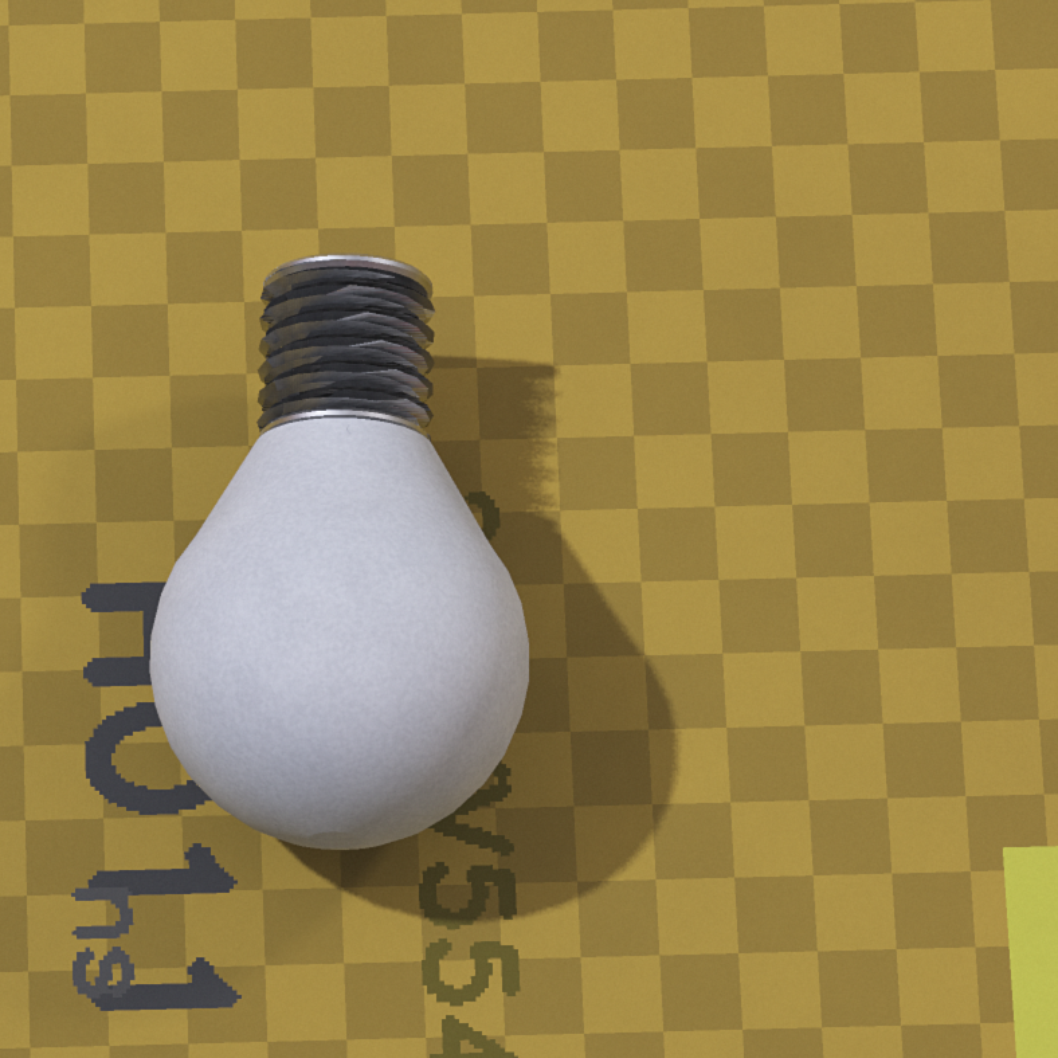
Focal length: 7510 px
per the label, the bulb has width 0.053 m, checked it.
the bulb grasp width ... 0.053 m
